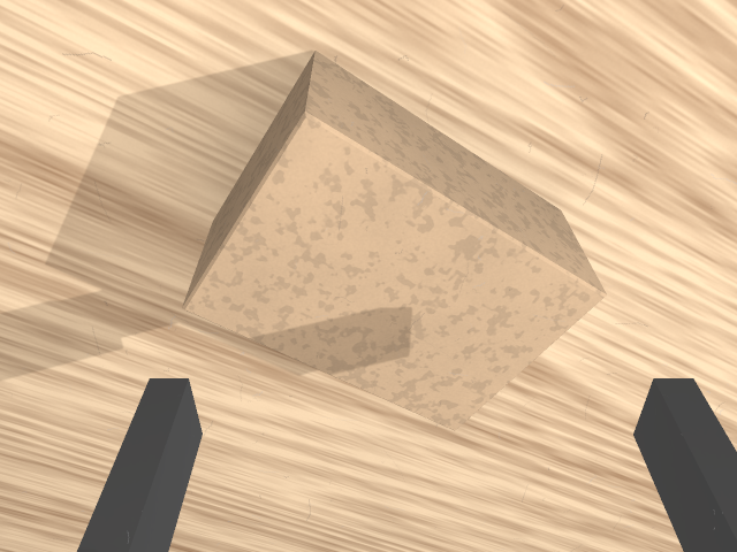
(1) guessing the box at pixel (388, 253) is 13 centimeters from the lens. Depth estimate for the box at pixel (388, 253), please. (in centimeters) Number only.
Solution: 15.9
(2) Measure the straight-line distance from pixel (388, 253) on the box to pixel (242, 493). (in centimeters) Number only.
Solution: 19
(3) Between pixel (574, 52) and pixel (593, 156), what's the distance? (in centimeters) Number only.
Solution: 3.5
